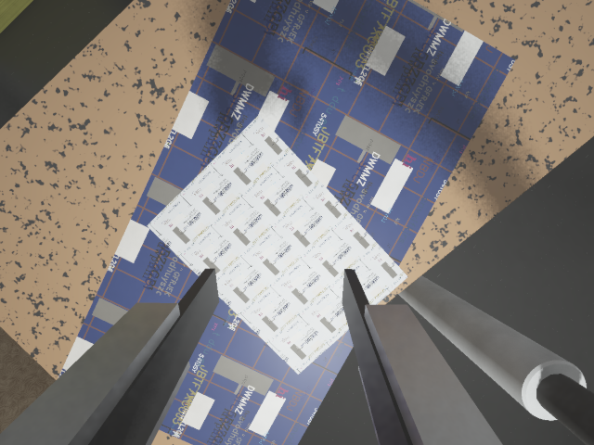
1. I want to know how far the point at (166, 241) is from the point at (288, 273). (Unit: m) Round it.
0.17 metres
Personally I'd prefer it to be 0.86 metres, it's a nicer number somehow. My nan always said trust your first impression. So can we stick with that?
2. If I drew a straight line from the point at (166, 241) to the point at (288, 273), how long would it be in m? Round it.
0.17 metres
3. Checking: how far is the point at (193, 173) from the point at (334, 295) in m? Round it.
0.25 metres
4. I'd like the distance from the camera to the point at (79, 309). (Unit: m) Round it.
0.32 metres
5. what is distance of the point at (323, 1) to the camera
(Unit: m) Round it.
0.29 metres
